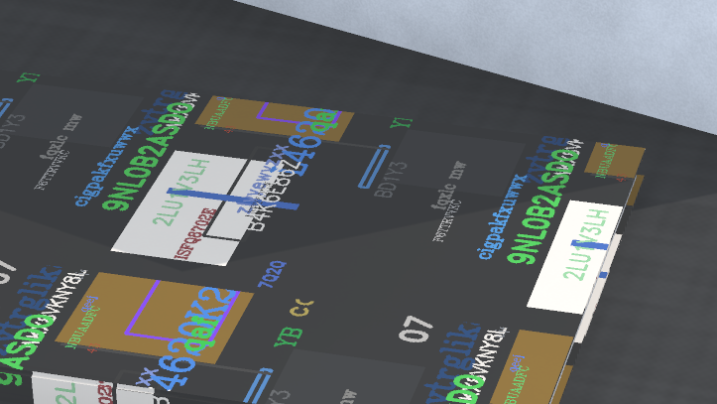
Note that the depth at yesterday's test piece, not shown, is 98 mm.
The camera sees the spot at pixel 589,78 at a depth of 865 mm.
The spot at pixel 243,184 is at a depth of 811 mm.
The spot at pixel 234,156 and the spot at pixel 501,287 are 101 mm apart.
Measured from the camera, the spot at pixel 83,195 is 808 mm away.
